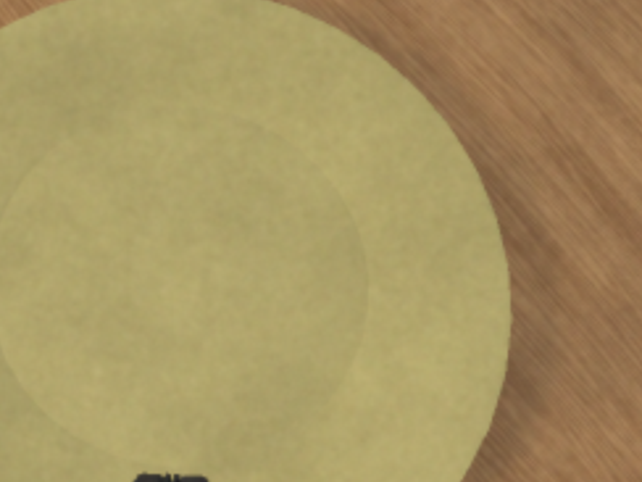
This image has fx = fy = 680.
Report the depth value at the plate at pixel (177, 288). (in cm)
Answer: 25.6 cm.
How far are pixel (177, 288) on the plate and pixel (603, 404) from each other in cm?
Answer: 19.9 cm.
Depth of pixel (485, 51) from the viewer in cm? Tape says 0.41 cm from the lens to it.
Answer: I think there's been a mix-up: it looks like 35.6 cm, not 0.41 cm.
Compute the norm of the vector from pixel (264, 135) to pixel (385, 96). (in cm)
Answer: 5.8 cm.
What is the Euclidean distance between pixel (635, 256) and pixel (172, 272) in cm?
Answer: 23.4 cm.
